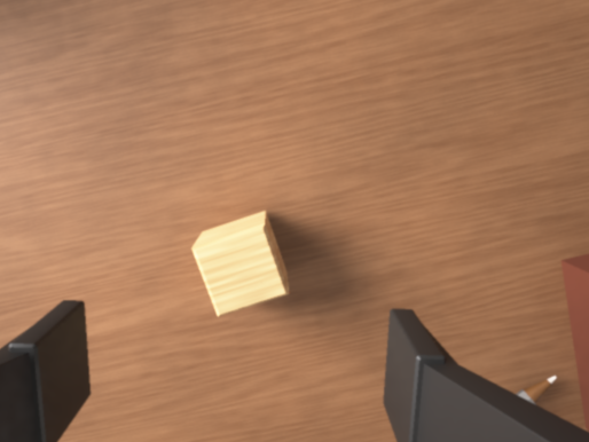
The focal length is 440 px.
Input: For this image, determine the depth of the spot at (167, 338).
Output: 204 mm
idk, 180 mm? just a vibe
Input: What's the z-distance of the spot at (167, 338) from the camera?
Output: 204 mm
